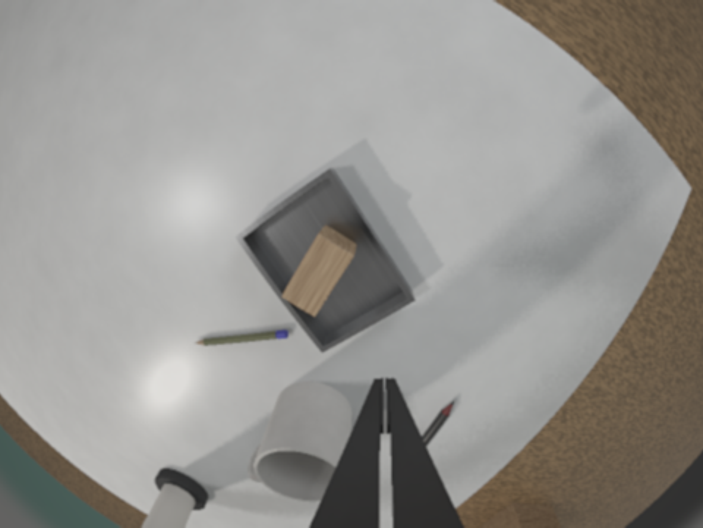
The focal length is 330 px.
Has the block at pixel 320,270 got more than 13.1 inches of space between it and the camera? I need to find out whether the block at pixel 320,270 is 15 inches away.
no

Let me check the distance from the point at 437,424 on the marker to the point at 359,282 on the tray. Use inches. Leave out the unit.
6.8

